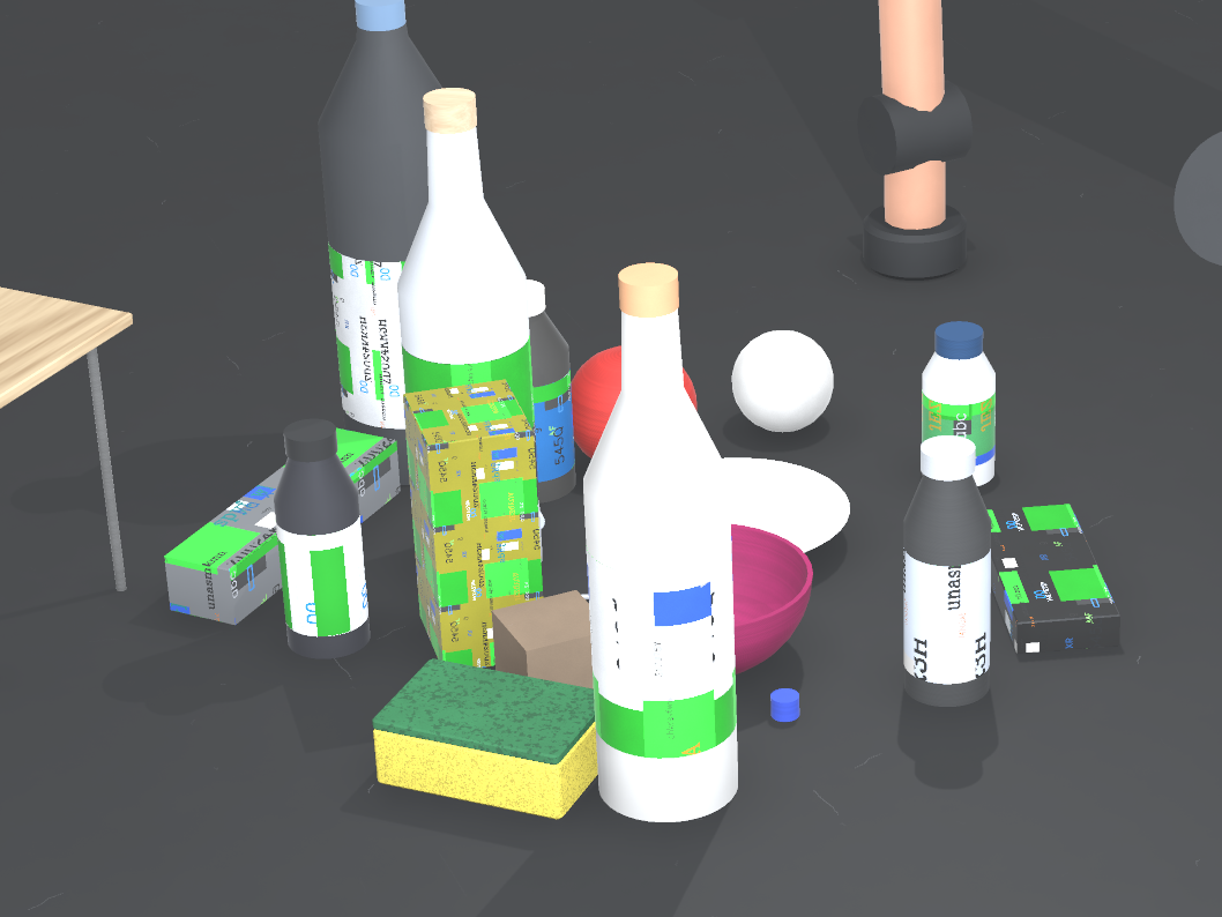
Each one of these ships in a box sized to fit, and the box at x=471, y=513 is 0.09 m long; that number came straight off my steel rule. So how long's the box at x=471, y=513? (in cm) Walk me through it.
Real size ≈ 9.0 cm (from the question)
No estimate is needed, so the answer is 9.0 cm.
